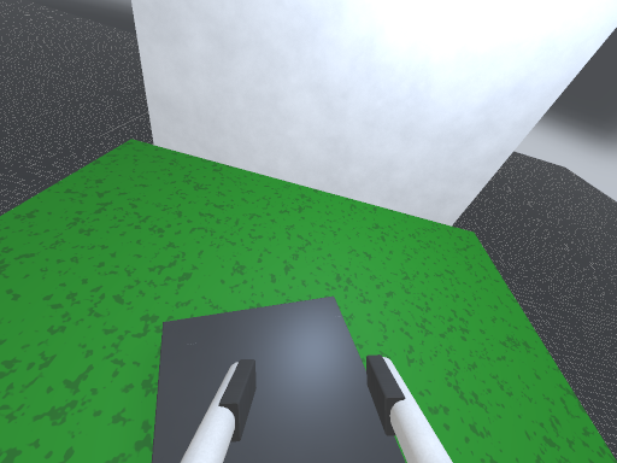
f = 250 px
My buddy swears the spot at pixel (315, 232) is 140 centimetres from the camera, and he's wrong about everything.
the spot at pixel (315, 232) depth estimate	45 centimetres
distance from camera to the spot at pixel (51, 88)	195 centimetres
